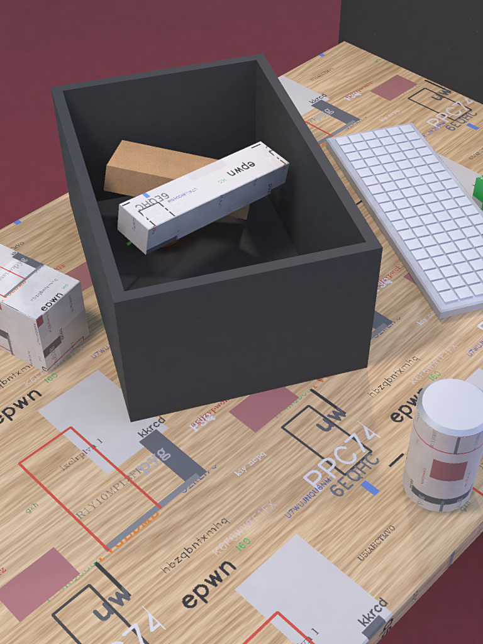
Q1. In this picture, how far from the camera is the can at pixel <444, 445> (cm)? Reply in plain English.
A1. It's about 82 cm away.

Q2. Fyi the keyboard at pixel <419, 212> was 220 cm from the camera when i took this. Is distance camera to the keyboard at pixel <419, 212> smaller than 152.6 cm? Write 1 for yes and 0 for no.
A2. 0

